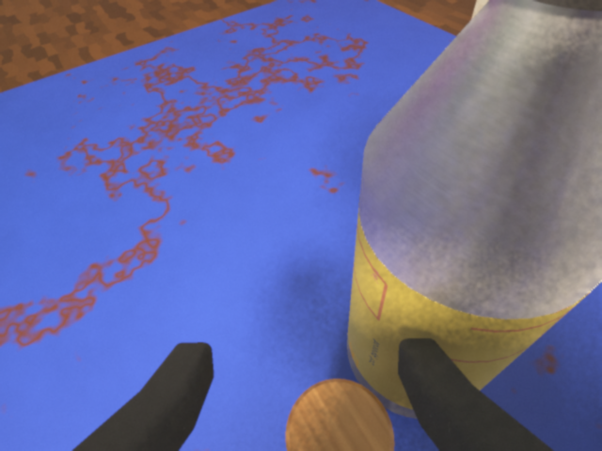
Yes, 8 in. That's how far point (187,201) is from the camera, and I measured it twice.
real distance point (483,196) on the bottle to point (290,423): 2 in.
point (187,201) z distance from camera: 8 in.
